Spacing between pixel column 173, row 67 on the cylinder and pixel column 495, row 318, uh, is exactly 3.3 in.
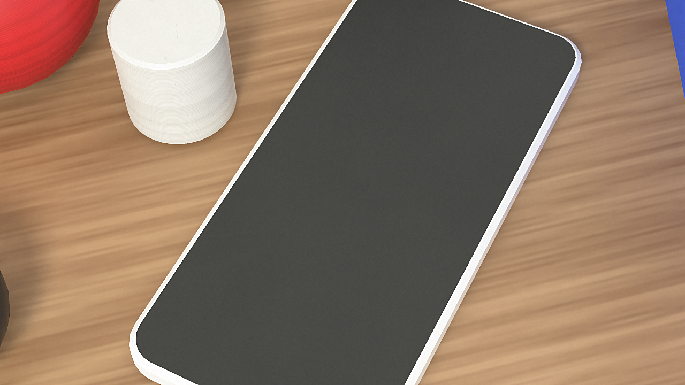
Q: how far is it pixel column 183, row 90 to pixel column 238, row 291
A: around 1.8 in
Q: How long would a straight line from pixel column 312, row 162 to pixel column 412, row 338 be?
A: around 1.9 in
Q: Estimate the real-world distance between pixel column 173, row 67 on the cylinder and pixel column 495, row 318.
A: 3.3 in
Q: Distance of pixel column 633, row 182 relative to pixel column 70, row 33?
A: around 5 in
